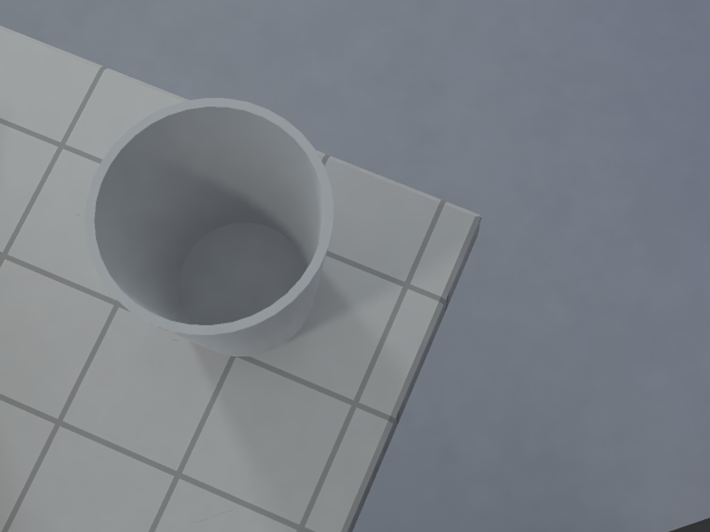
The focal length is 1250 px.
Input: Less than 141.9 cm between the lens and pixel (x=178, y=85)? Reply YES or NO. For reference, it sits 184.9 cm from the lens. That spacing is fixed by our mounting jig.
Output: NO
